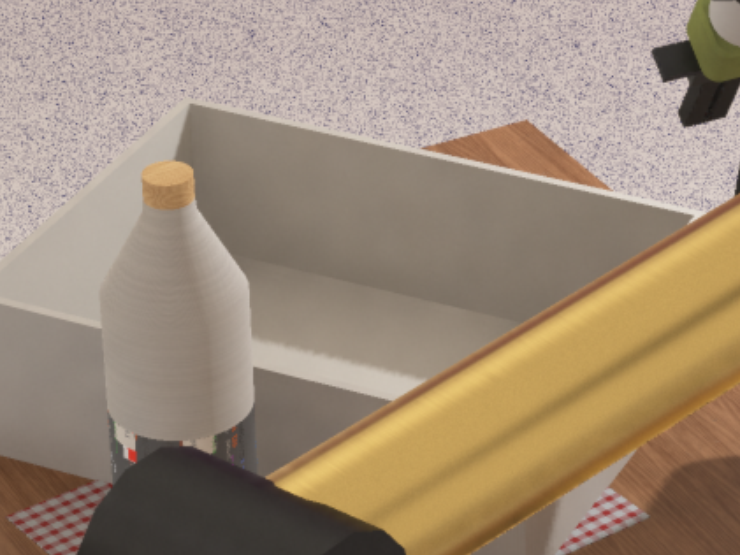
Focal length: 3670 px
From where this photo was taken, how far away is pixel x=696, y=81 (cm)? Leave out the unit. 219
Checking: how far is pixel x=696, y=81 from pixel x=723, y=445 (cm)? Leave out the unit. 34
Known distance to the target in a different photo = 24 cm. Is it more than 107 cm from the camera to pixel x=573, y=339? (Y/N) Y
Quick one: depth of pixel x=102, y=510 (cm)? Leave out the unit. 149
